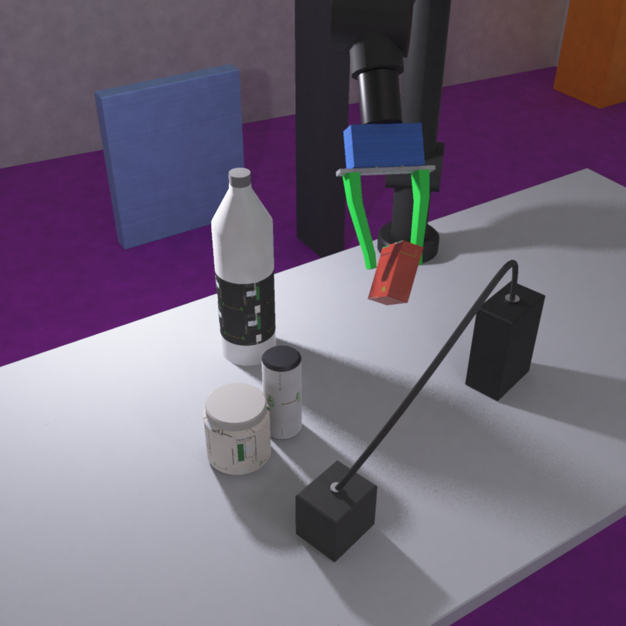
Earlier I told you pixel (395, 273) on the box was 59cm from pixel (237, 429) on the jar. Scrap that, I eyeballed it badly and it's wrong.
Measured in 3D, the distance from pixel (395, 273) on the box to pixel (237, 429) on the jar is 28cm.
